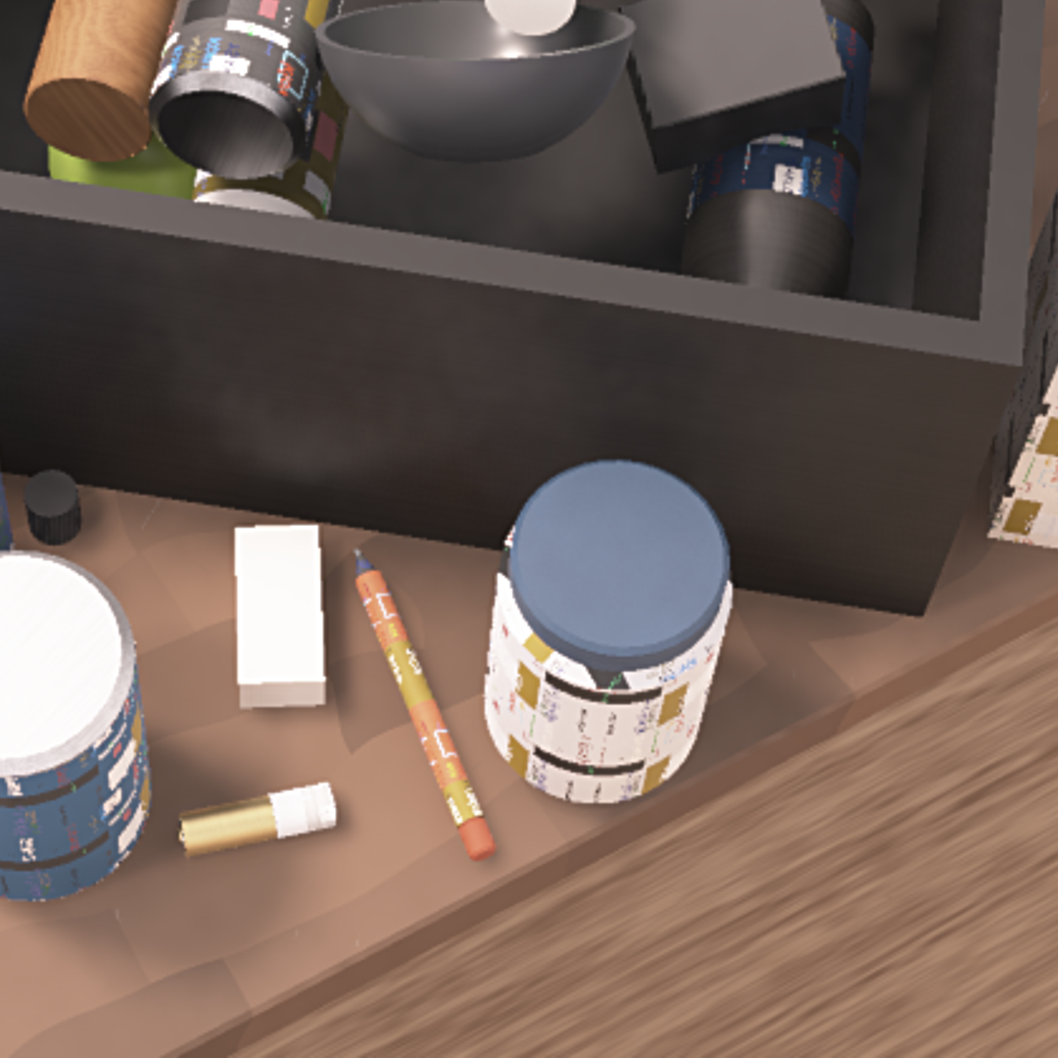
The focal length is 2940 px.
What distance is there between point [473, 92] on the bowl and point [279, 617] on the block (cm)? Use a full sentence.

A string stretched from point [473, 92] on the bowl to point [279, 617] on the block would measure 19.7 centimetres.

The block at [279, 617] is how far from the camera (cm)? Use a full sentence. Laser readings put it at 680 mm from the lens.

The block at [279, 617] has a depth from the camera of 68 centimetres.

